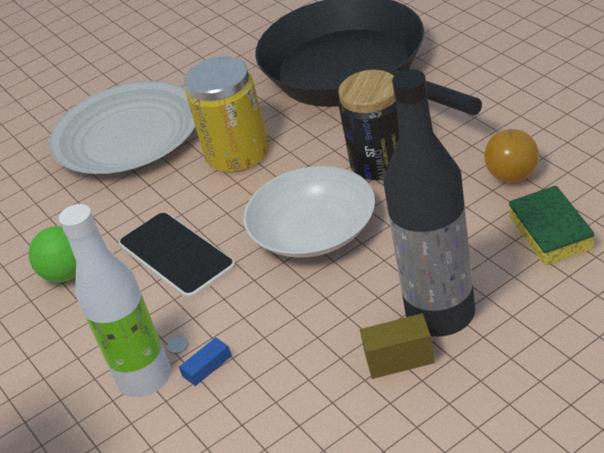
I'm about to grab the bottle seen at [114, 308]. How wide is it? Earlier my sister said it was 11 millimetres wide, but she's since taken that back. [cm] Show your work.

Depth ≈ 107.0 cm
Edge pixels: (83, 311), (138, 288)
Apparent span = √((138 − 83)² + (311 − 288)²) = 60 px
Focal length ≈ 1080 px
Physical span = depth × apparent span / focal length = 107.0 × 60 / 1080 = 5.9 cm
